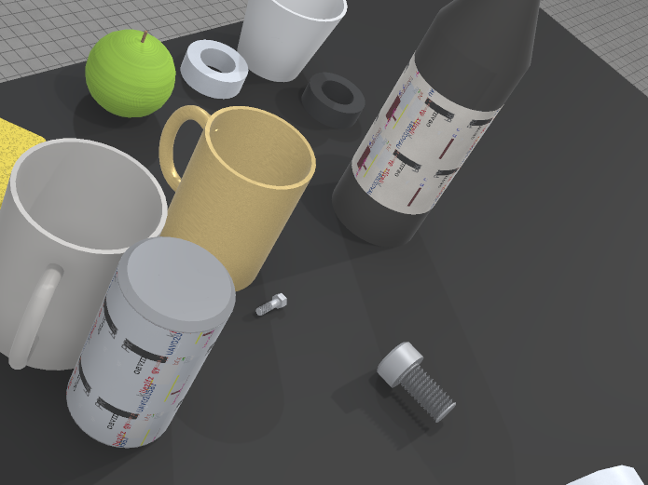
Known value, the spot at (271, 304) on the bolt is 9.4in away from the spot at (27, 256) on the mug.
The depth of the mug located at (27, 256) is 25.3in.
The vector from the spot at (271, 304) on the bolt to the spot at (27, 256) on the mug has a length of 9.4in.
